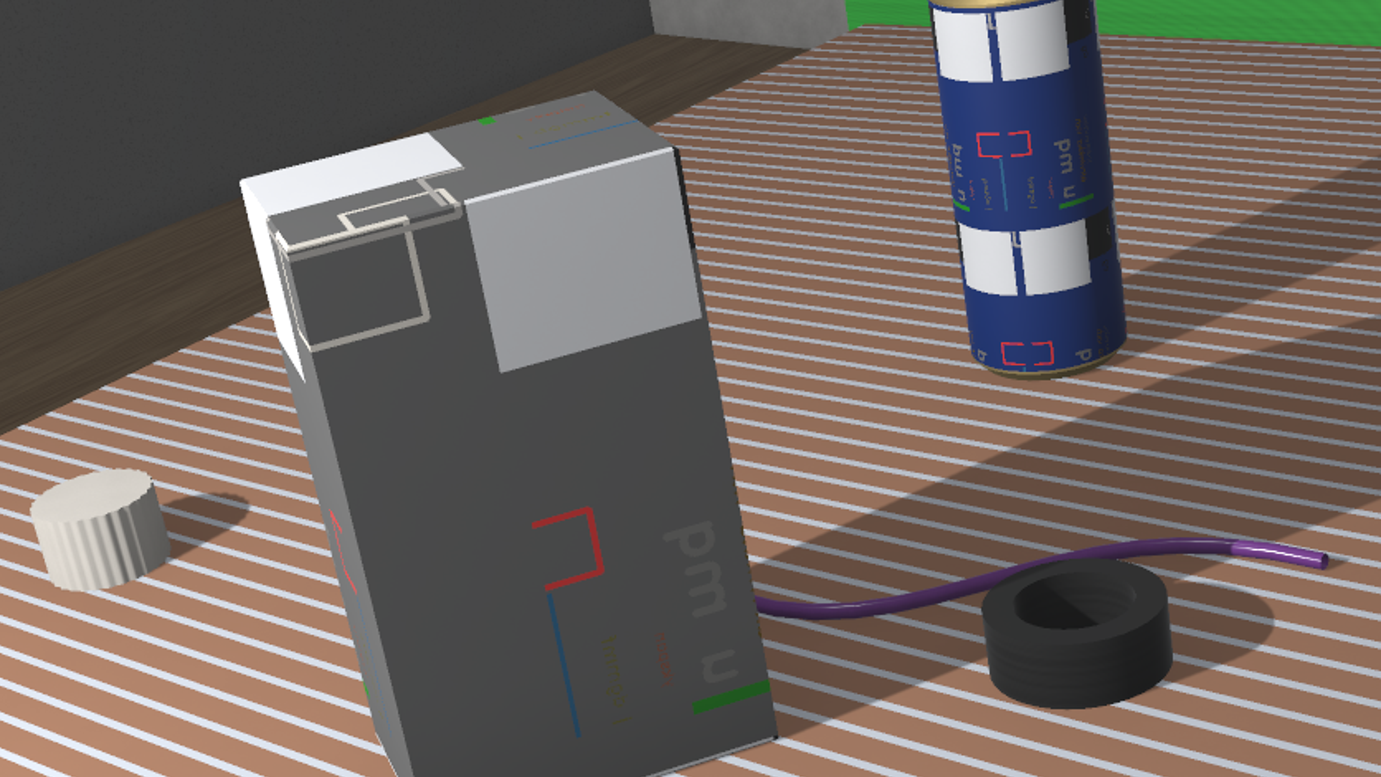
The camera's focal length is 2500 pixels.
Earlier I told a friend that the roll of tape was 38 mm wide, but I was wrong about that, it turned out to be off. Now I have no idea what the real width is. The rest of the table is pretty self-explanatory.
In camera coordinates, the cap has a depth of 809 mm.
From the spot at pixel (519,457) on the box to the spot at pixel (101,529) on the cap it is 254 mm.
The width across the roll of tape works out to 47 mm.
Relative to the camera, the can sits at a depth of 802 mm.
